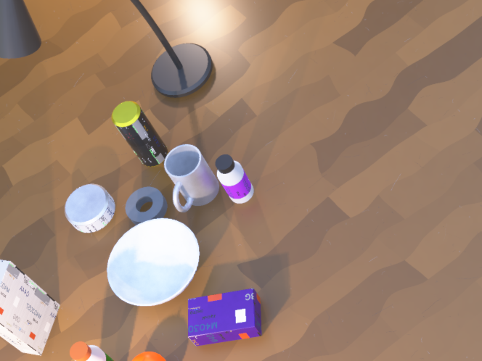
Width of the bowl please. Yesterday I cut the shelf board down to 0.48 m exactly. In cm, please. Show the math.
Distance from the camera ≈ 161.2 cm
Edges: (108, 262), (197, 262)
Size in the image = 197 - 108 = 89 px
Focal length ≈ 960 px
Actual size = distance from the camera * size in the image / focal length = 161.2 * 89 / 960 = 14.9 cm
